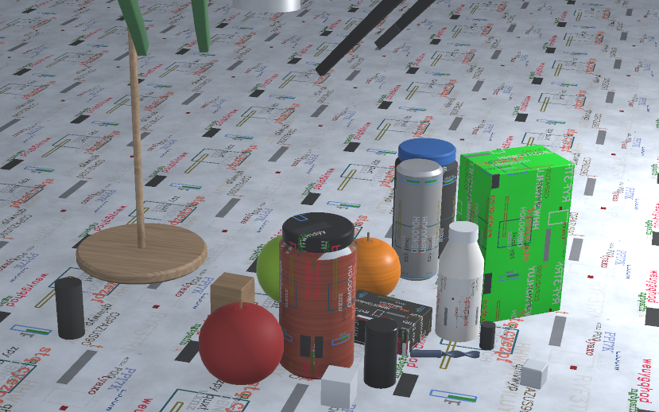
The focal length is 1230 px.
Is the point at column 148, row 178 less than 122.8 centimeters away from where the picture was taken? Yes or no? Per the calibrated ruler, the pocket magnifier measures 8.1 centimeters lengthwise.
no
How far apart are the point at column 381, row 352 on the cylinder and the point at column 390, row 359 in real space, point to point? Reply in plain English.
I'd say 1.3 centimeters.
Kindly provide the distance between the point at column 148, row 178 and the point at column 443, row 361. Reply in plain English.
The distance is about 63.7 centimeters.
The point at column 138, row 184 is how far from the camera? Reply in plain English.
Approximately 143.4 centimeters.
